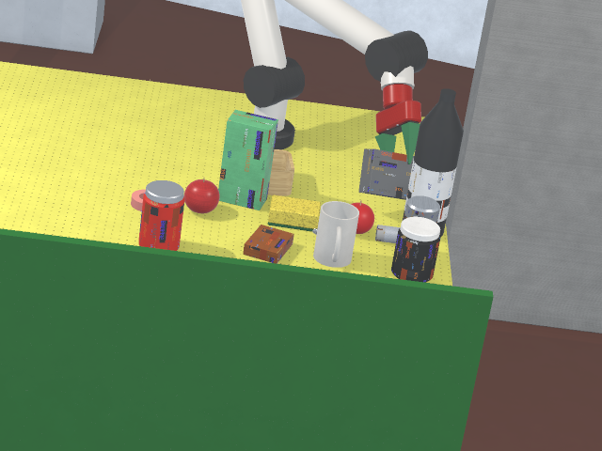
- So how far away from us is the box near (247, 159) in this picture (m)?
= 3.62
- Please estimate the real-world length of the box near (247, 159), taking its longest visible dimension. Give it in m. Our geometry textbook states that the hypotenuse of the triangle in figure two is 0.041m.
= 0.19
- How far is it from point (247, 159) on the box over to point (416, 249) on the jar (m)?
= 0.41
